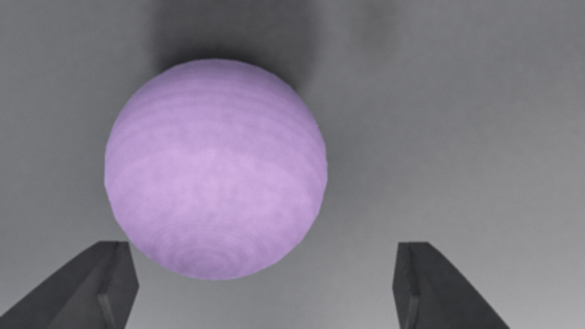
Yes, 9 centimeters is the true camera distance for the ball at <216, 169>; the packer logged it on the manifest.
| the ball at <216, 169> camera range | 9 centimeters |
